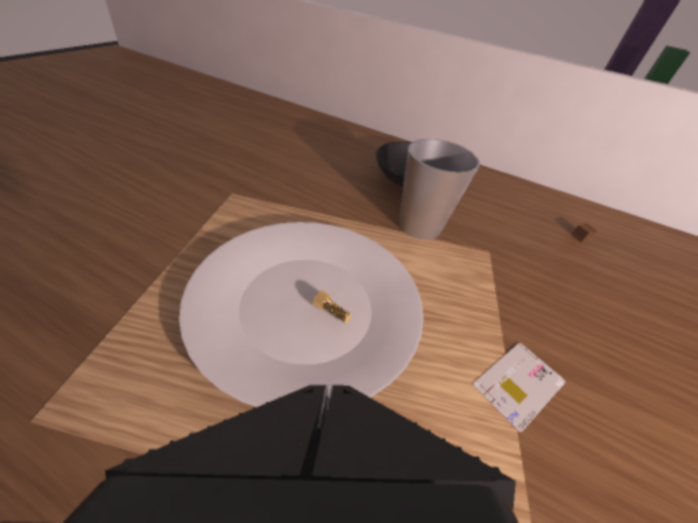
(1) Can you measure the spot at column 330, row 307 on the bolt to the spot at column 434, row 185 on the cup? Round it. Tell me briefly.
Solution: I get 19 centimeters.
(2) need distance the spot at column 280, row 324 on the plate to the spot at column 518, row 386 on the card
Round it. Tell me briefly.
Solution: 24 centimeters or so.
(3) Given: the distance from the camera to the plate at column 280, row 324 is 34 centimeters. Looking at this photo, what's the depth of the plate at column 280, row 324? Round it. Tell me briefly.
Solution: It's 34 centimeters away.
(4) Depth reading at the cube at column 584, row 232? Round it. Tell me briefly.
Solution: It's 51 centimeters away.
